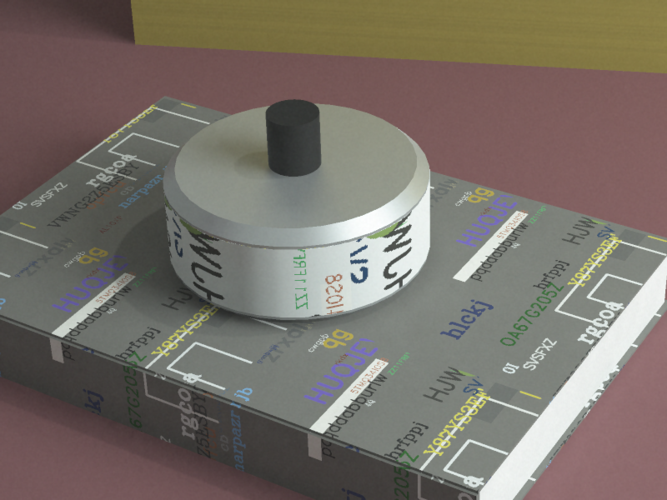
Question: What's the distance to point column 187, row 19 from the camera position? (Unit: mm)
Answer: 755 millimeters

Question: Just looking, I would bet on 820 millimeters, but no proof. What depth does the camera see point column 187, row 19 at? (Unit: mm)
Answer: 755 millimeters

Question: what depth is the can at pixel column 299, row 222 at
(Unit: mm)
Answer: 532 millimeters

